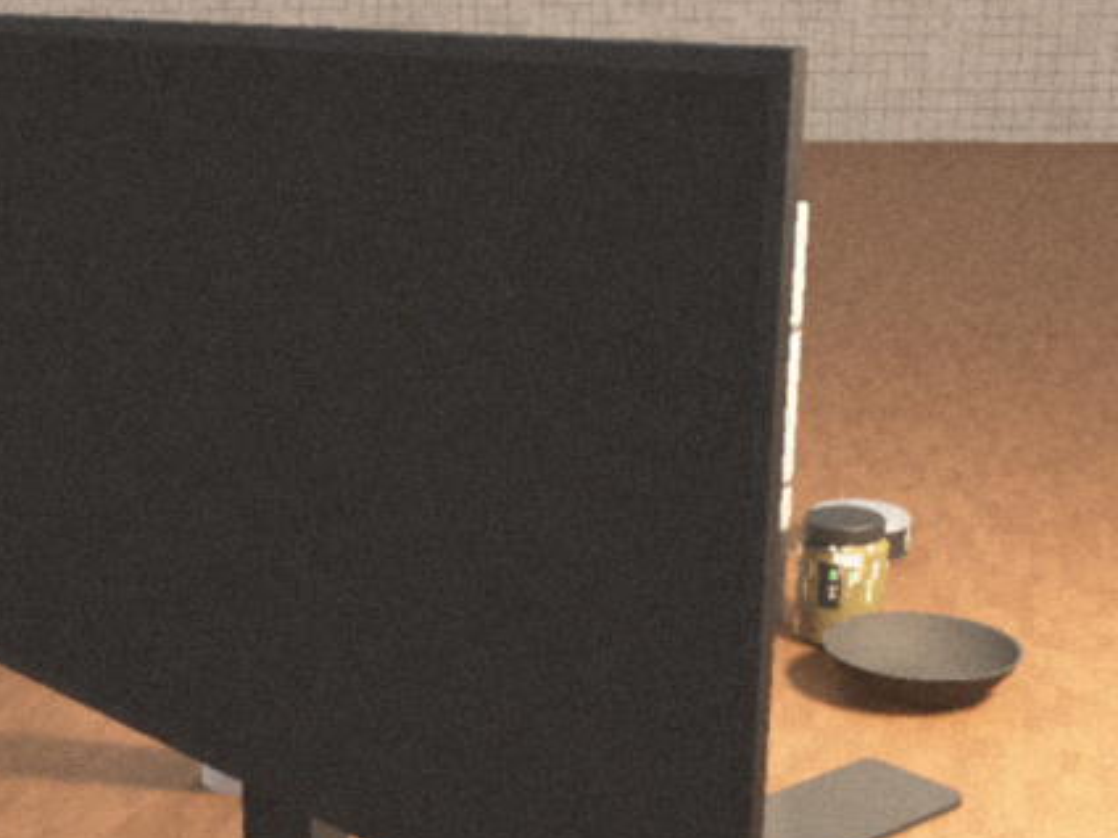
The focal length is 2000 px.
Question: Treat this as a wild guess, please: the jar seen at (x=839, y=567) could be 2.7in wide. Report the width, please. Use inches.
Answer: 2.5in

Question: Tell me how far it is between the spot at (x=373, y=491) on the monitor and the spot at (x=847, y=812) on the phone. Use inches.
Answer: 18.8in

